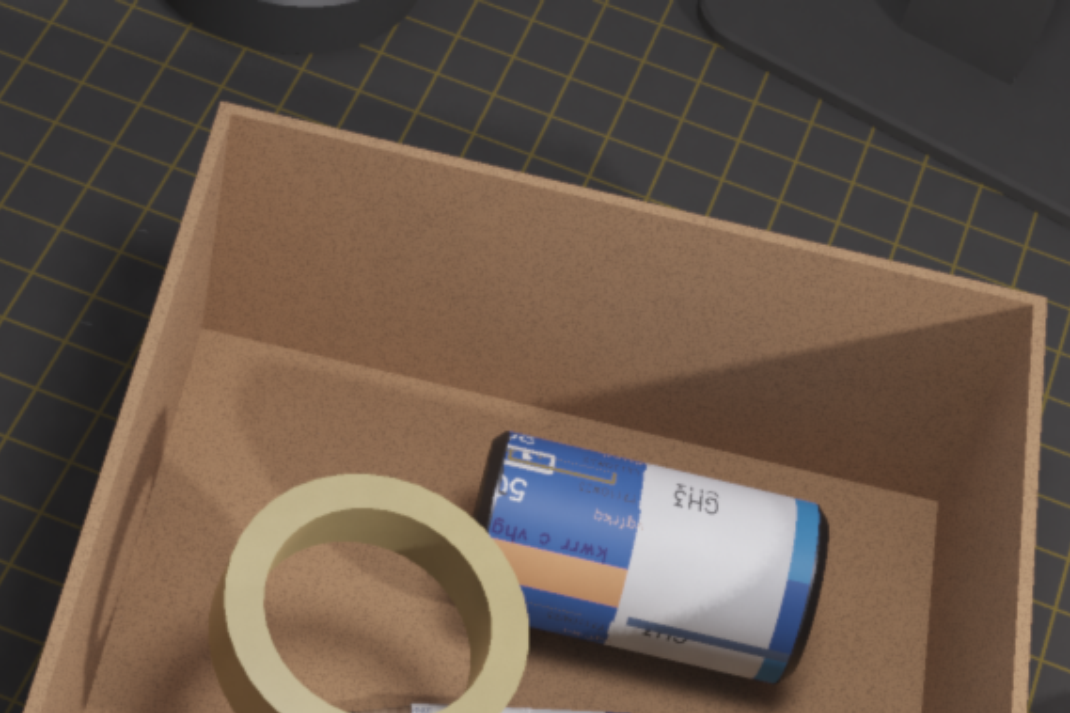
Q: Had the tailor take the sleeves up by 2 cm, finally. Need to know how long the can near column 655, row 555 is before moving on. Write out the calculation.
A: Distance ≈ 97.5 cm
Opposite edges: (472, 517), (818, 599)
Size in pixels = √((818 - 472)² + (599 - 517)²) = 356 px
Focal length ≈ 2820 px
Real size = distance · size in pixels / focal length = 97.5 · 356 / 2820 = 12.3 cm
